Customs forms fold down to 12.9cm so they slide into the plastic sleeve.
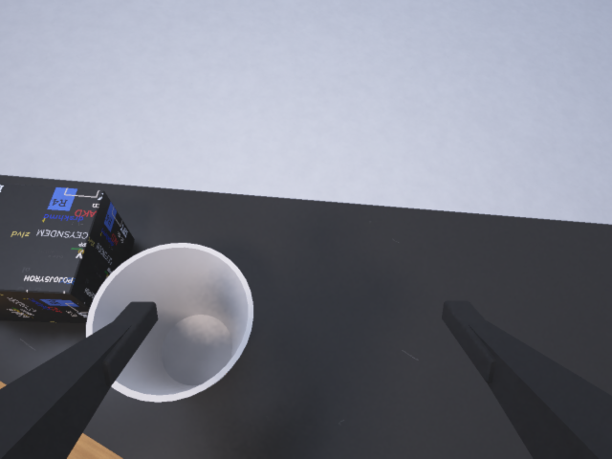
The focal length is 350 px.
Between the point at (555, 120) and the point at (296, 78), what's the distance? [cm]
around 141.6cm
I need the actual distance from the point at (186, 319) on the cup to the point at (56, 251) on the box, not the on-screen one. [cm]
around 11cm
